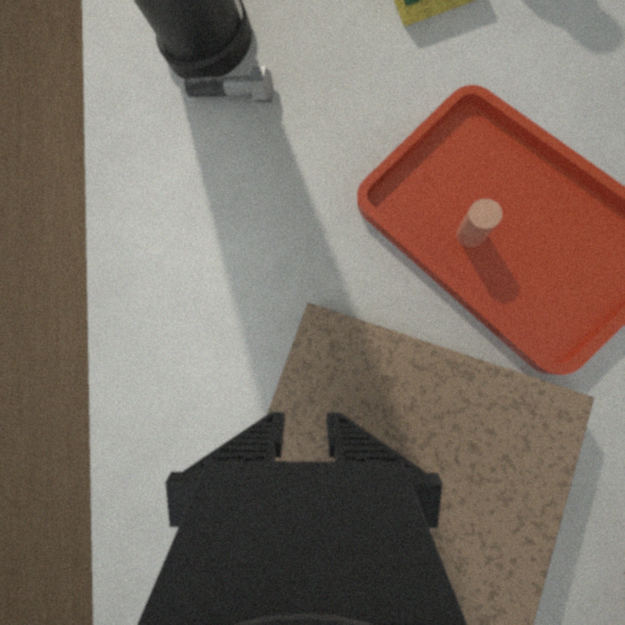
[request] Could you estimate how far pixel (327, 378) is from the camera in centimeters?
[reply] 25.8 centimetres
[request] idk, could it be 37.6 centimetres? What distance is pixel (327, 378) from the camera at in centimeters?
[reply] 25.8 centimetres
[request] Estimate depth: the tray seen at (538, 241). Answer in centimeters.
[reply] 27.9 centimetres
